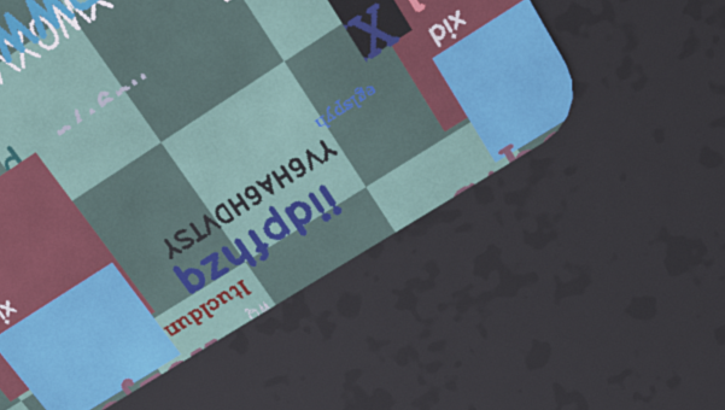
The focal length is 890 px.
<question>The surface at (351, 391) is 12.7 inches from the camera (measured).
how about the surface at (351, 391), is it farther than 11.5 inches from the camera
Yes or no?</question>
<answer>yes</answer>
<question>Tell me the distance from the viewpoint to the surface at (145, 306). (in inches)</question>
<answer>12.3</answer>
